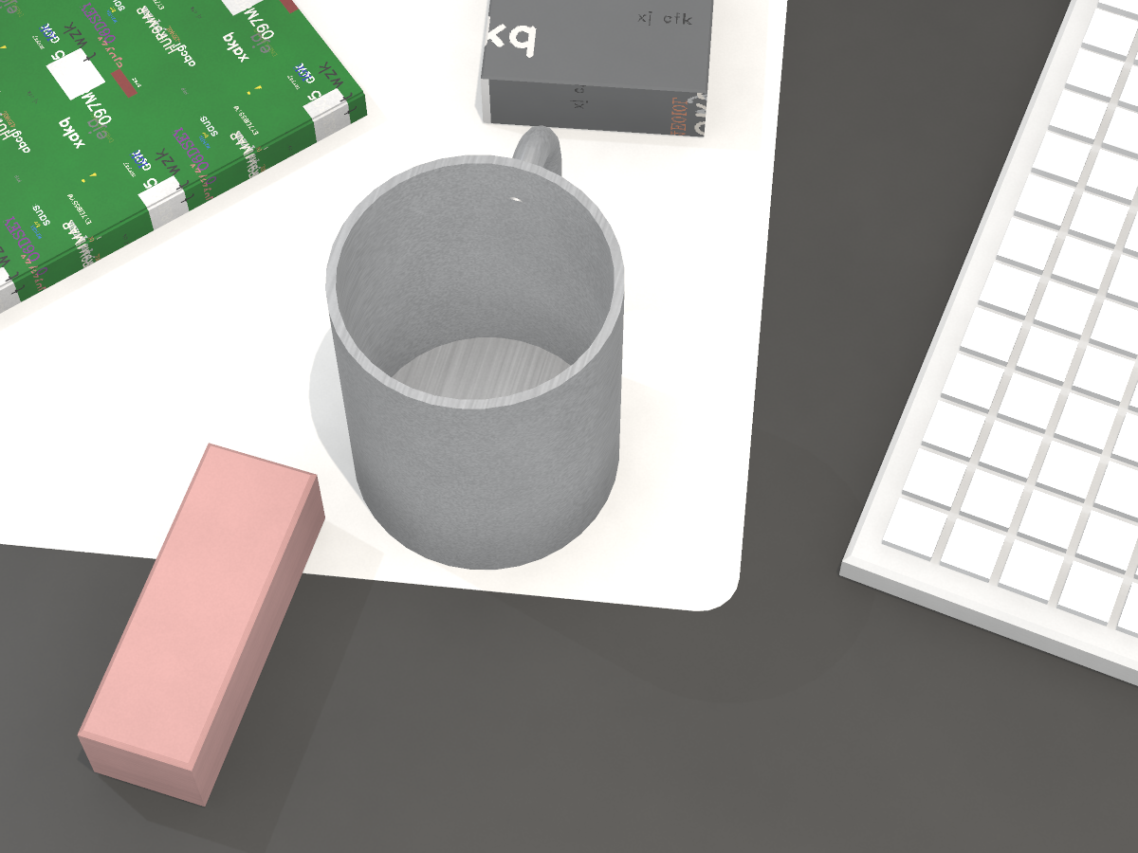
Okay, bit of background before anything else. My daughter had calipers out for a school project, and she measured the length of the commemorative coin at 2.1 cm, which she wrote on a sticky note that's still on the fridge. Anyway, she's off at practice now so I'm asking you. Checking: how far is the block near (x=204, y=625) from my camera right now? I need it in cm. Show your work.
Real size: about 10.7 cm
Edges: (135, 784), (270, 461)
Size in pixels = sqrt((270 - 135)^2 + (784 - 461)^2) = 350 px
Focal length: about 2520 px
Depth = focal length * real size / size in pixels = 2520 * 10.7 / 350 = 77.0 cm
